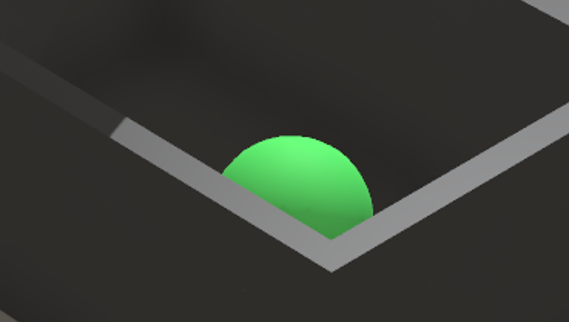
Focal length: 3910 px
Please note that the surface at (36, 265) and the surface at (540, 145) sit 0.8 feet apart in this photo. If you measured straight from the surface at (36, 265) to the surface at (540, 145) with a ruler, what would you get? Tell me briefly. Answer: Straight line: 0.8 feet.
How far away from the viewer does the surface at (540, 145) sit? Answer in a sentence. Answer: It's 5.5 feet away.
